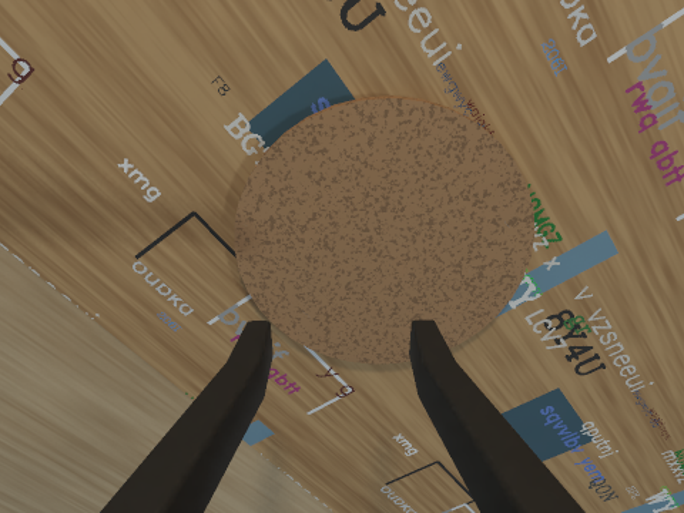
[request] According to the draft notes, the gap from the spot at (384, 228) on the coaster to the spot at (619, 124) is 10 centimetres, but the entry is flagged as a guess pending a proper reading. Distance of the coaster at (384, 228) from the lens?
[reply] 15.7 centimetres
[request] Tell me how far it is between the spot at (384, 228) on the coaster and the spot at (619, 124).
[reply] 7.9 centimetres
